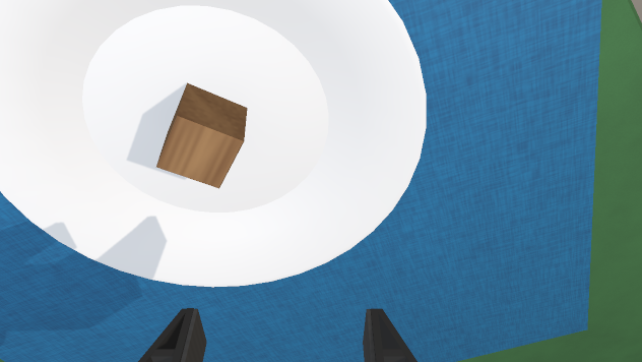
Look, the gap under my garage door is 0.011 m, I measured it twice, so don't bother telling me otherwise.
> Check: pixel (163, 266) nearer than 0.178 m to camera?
no
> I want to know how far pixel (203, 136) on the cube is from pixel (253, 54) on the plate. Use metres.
about 0.045 m
